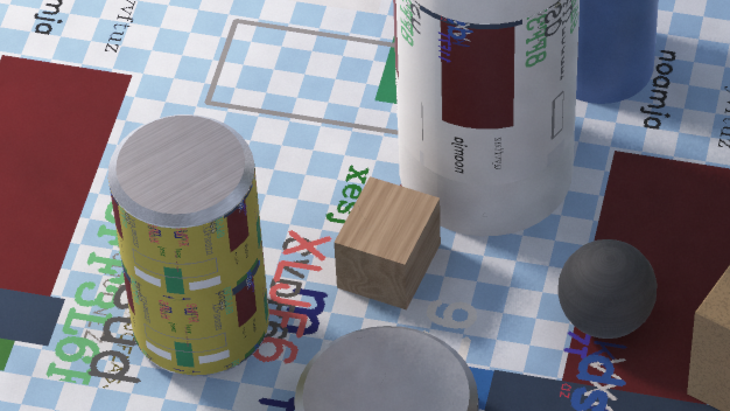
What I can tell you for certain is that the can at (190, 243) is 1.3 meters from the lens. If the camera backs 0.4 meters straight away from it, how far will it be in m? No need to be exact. 1.7 meters
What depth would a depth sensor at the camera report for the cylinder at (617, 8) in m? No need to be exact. Around 1.4 meters
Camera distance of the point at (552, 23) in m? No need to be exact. Around 1.3 meters
